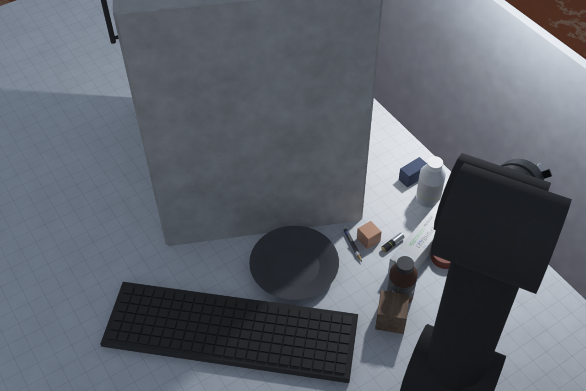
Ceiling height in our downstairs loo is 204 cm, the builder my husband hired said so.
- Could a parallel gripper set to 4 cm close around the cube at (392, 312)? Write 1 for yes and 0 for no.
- 0
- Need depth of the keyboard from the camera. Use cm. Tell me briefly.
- Depth: 136 cm.
